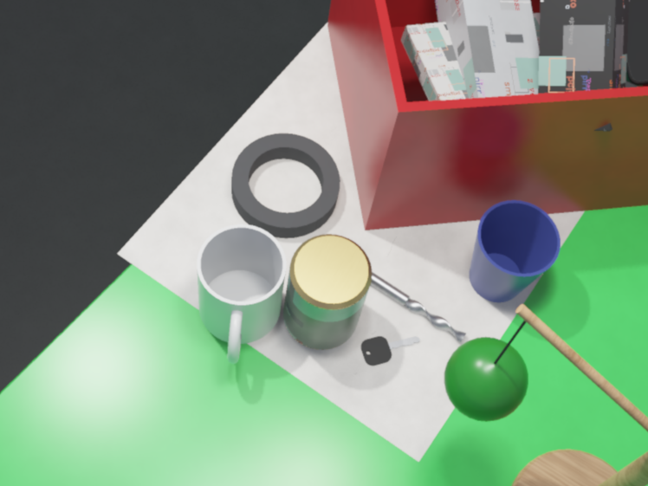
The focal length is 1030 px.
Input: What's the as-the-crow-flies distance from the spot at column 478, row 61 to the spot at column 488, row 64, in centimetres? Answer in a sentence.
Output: It's about 1 centimeter.
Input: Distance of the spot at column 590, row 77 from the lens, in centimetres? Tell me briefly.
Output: Looks like 93.1 centimeters.
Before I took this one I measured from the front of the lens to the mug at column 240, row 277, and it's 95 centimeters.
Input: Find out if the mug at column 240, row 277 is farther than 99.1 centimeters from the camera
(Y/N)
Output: N.
